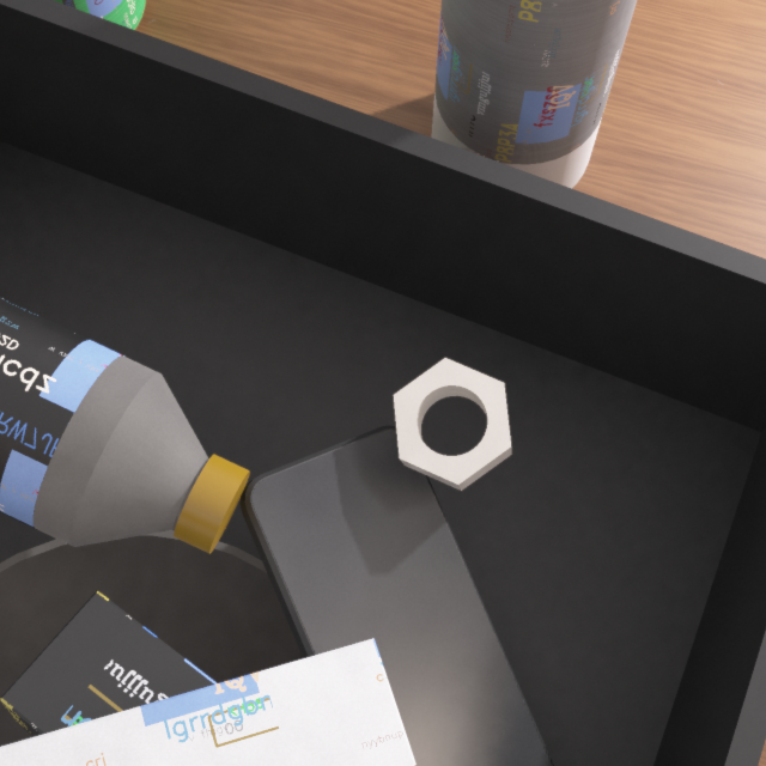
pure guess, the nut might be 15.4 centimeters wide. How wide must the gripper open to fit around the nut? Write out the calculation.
Depth: about 42.4 cm
Edge pixels: (396, 429), (508, 418)
Size in the image = sqrt((508 - 396)^2 + (429 - 418)^2) = 113 px
Focal length: about 1240 px
Actual size = depth * size in the image / focal length = 42.4 * 113 / 1240 = 3.9 cm
